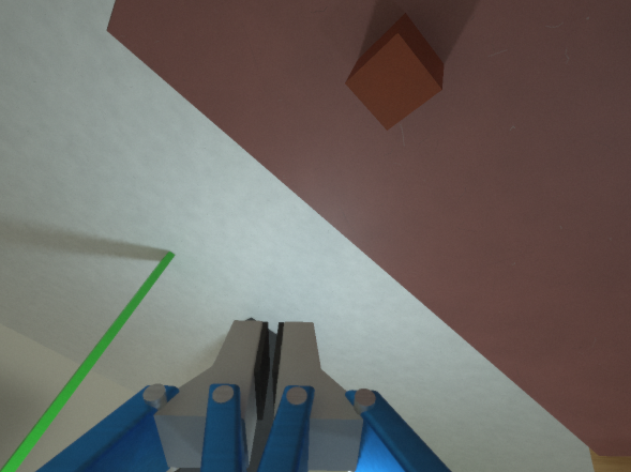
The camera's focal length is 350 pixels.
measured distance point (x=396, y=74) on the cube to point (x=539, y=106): 11 centimeters
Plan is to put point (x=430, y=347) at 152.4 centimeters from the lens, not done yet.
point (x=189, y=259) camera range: 166.3 centimeters
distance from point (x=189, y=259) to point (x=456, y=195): 153.9 centimeters
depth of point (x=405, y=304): 144.7 centimeters
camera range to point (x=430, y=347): 162 centimeters
